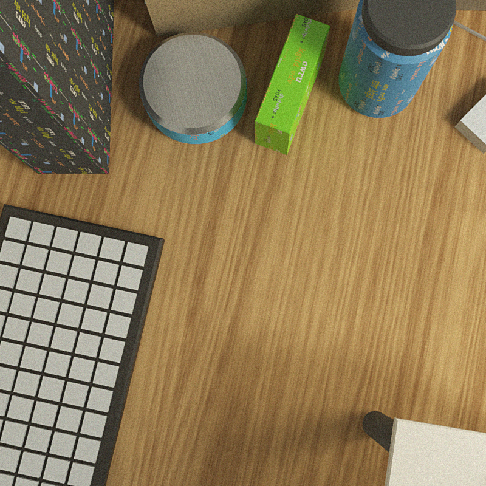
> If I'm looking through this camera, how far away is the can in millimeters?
Around 557 mm.
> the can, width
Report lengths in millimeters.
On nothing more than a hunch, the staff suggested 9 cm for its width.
Around 84 mm.
